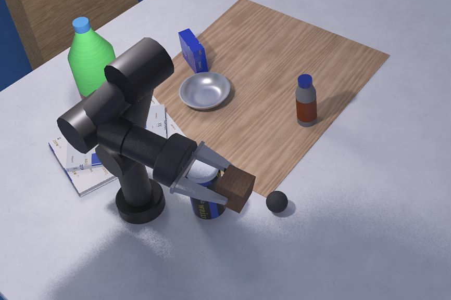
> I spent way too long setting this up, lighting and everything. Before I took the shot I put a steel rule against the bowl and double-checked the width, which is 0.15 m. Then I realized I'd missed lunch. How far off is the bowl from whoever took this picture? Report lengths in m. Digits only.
2.35
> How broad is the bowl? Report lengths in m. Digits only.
0.15
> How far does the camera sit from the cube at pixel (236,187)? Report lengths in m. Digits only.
1.58
